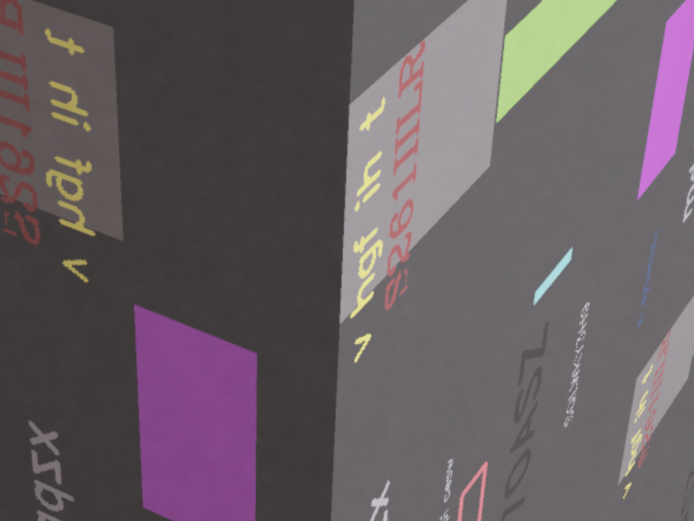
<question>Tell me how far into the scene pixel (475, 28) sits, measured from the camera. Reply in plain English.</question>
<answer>Its depth is about 0.158 m.</answer>
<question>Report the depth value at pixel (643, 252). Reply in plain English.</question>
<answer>Somewhere near 0.242 m.</answer>
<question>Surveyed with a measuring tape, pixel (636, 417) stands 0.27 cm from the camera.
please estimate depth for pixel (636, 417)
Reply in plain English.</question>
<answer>0.27 cm can't be right. It looks like about 0.273 m.</answer>
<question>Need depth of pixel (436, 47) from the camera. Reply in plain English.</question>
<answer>0.151 m.</answer>
